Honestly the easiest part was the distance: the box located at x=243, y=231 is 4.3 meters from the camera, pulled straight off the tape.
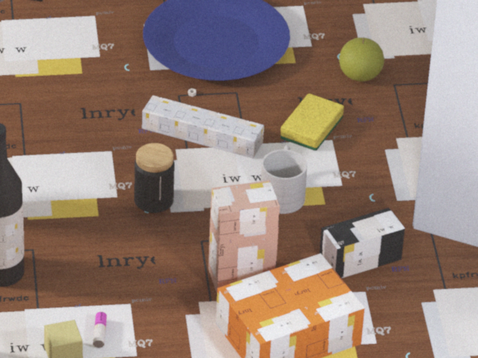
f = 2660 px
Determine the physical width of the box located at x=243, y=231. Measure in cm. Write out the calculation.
Distance from the camera ~ 430.0 cm (given)
Opposite edges: (210, 235), (277, 238)
Apparent span = sqrt((277 - 210)**2 + (238 - 235)**2) = 67 px
Physical span = distance from the camera * apparent span / focal length = 430.0 * 67 / 2660 = 10.8 cm
